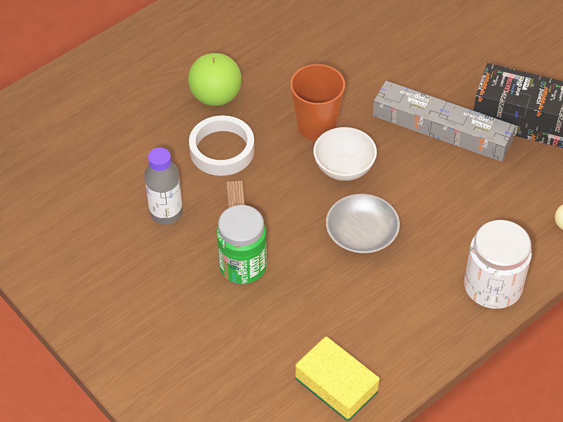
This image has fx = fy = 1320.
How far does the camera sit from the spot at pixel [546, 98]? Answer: 1.91 m.
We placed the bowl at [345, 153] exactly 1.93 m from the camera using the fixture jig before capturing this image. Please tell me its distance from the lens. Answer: 1.93 m.
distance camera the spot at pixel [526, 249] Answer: 1.7 m.
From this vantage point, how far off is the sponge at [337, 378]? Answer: 1.66 m.
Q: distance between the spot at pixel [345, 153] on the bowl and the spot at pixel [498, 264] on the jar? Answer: 0.34 m.
